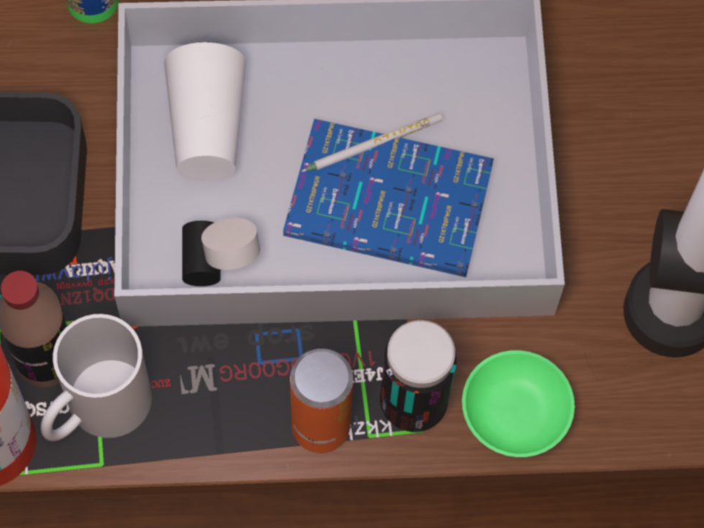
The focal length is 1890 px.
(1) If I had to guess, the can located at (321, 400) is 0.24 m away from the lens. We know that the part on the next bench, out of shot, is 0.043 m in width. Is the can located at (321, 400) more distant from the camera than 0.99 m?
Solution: Yes
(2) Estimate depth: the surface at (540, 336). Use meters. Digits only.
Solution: 1.75
